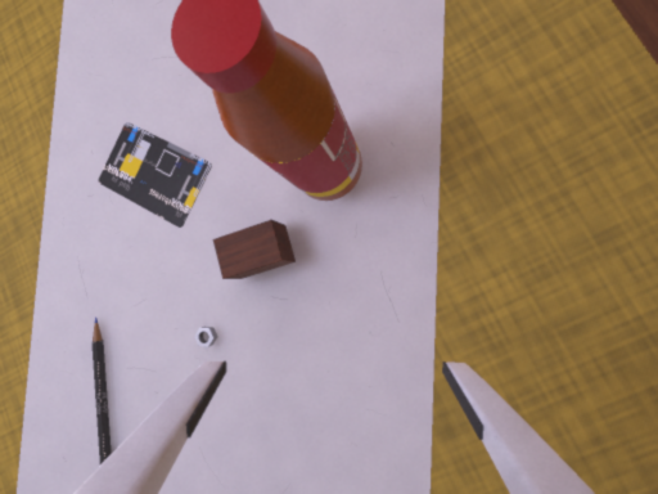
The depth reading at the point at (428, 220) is 247 mm.
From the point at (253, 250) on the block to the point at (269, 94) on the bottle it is 124 mm.
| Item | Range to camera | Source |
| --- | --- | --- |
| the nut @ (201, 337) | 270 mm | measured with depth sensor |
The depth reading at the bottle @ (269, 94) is 133 mm.
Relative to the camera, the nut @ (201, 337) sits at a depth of 270 mm.
